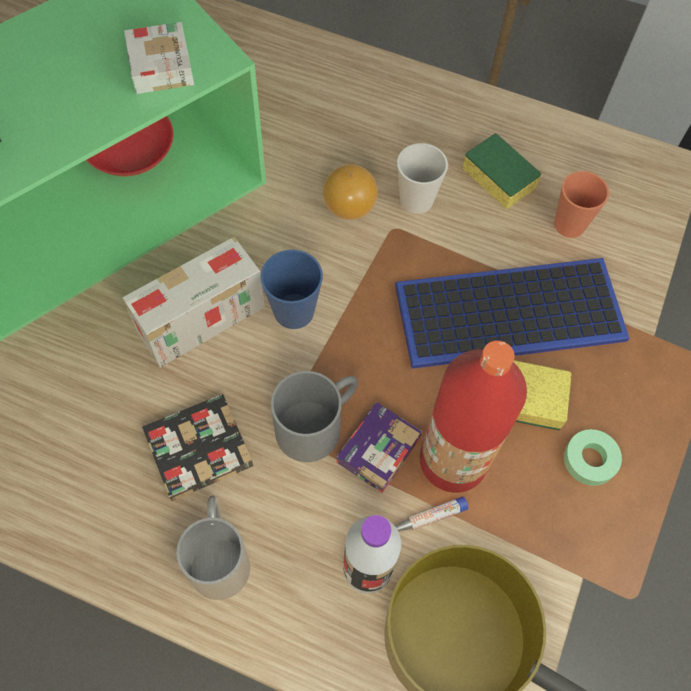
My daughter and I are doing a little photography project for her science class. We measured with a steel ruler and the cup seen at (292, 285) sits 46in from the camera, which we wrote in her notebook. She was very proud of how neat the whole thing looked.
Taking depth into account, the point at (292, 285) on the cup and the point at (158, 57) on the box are 13.2in apart.
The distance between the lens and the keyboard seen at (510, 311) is 45.9in.
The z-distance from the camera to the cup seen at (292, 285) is 46in.
